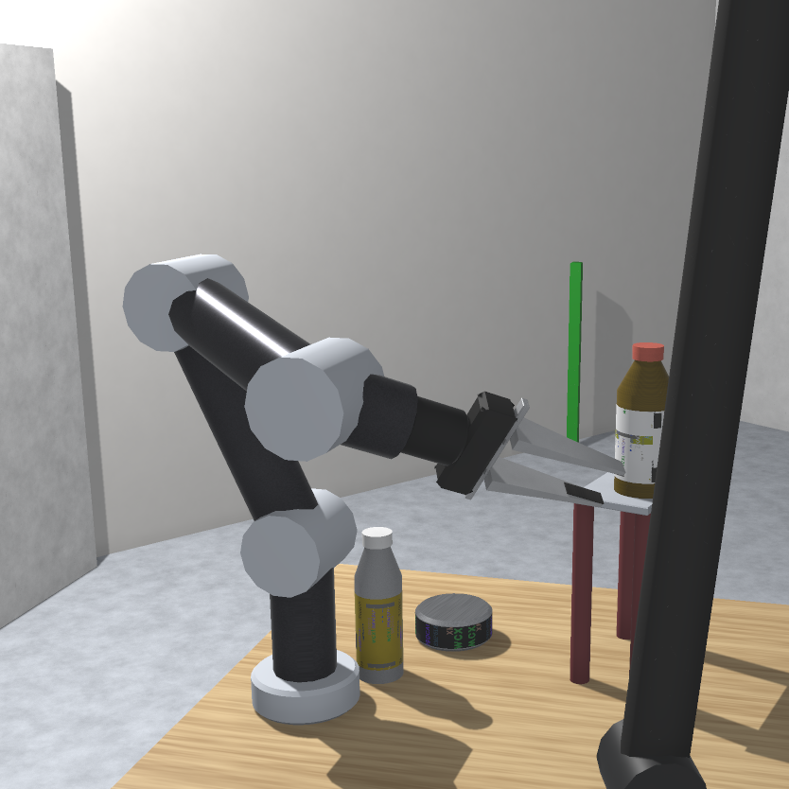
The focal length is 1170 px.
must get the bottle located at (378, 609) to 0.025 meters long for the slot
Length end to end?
0.161 meters
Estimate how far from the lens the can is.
1.251 meters
